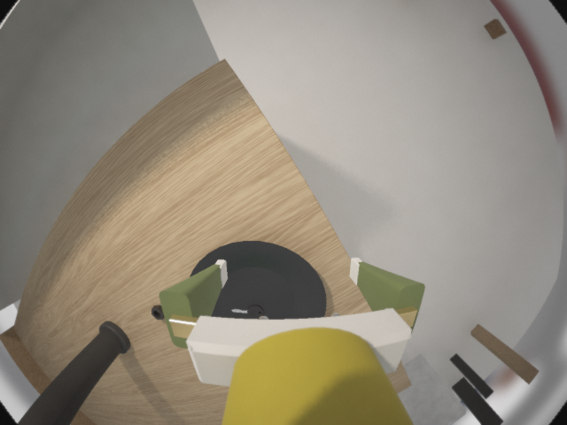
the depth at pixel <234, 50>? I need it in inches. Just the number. 37.1
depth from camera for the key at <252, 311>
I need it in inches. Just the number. 12.8
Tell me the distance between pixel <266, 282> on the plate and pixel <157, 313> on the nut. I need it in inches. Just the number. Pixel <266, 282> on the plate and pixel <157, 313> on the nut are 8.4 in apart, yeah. 8.4
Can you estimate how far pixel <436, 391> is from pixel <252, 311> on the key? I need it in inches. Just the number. 64.5
